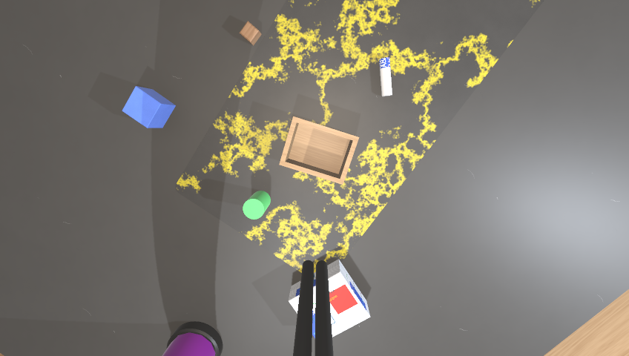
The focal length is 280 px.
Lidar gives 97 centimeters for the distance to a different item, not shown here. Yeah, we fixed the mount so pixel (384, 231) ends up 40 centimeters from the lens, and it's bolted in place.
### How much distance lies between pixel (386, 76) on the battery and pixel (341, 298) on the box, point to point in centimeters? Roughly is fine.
I get 29 centimeters.

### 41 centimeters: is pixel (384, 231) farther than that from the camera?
no

